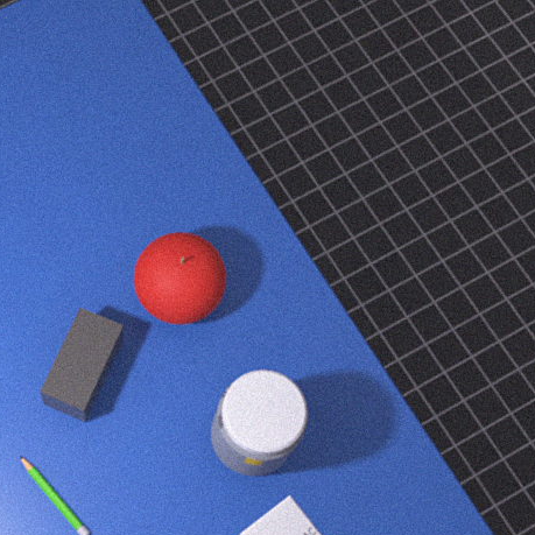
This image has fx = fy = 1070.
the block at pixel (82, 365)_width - 0.04 m
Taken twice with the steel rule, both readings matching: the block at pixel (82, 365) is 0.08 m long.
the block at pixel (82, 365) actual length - 0.08 m
